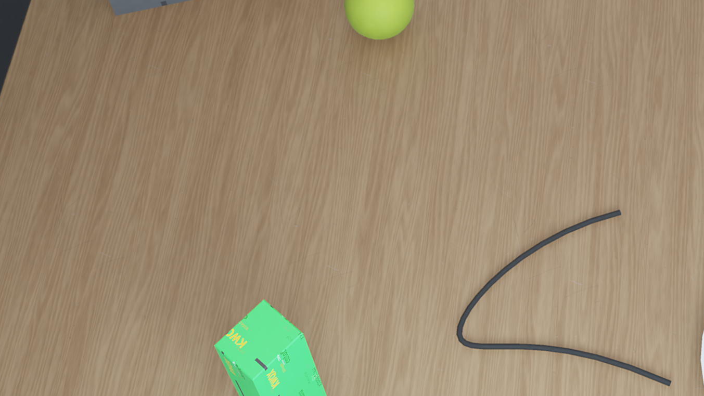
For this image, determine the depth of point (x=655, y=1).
about 51.7 inches
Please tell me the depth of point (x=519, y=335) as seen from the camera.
about 45.5 inches
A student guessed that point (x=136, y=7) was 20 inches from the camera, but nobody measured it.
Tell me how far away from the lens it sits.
about 54.6 inches
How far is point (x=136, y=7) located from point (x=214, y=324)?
about 14 inches
